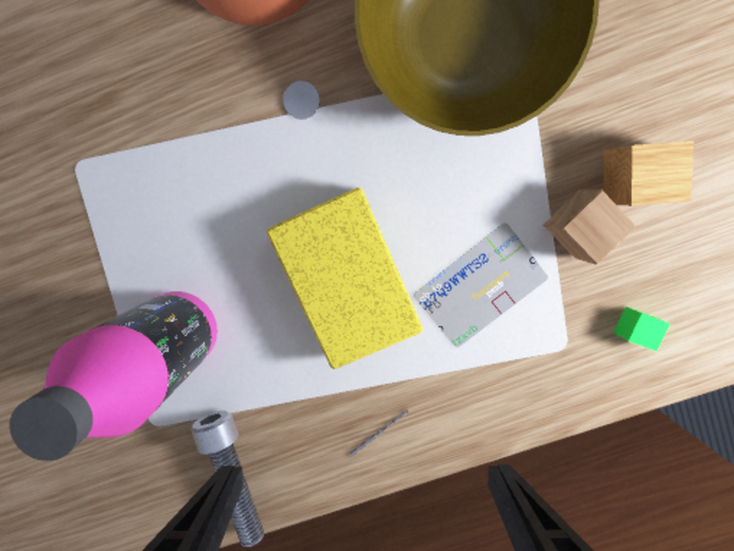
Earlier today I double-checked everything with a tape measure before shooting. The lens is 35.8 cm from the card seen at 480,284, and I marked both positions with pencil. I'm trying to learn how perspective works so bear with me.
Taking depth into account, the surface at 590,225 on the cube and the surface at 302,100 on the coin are 20.7 cm apart.
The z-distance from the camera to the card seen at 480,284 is 35.8 cm.
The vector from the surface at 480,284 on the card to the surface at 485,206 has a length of 5.6 cm.
